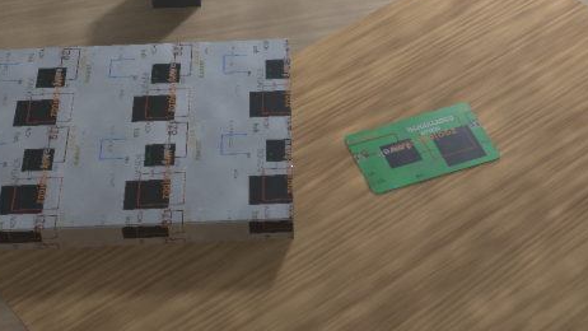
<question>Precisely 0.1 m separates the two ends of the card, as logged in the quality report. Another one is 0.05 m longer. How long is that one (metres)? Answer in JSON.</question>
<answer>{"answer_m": 0.15}</answer>
